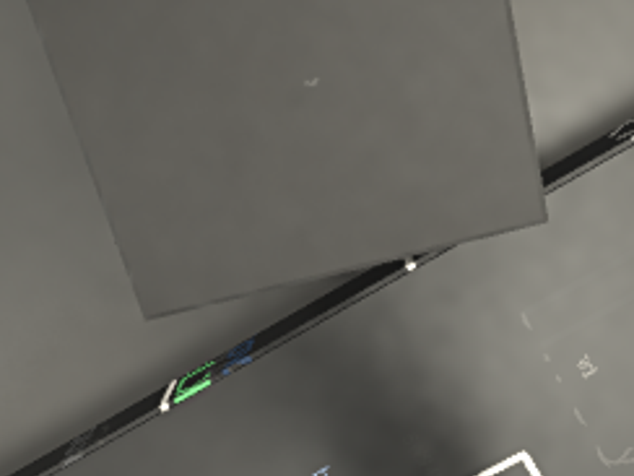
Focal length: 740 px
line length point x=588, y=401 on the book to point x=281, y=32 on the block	94 mm
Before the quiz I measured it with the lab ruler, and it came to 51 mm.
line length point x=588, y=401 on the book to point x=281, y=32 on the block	51 mm
